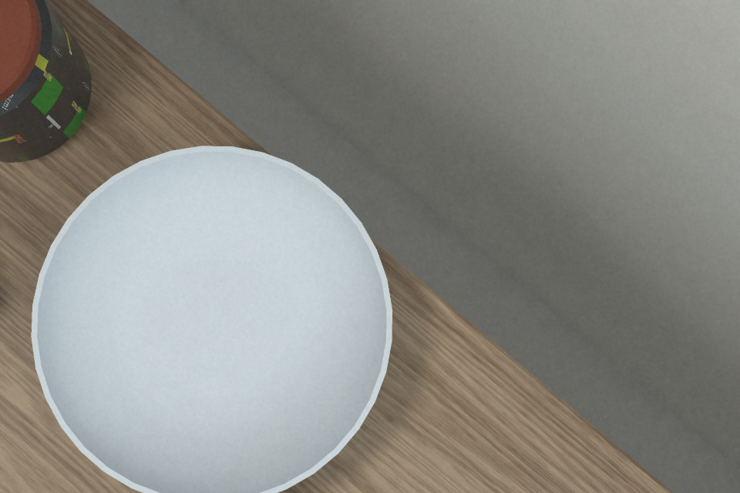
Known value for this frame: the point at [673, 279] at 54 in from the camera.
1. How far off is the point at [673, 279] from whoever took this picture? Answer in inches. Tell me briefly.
Depth: 54 in.
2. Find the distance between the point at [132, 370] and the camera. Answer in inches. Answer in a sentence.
It's 37.7 in away.
